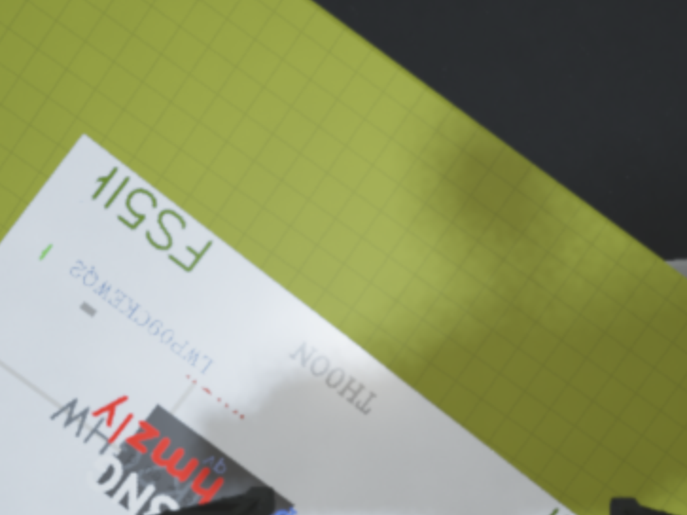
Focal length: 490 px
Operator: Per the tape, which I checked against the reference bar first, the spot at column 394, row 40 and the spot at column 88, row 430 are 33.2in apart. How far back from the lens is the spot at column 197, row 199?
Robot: 6.3in
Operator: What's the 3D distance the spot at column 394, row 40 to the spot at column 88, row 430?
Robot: 33.2in
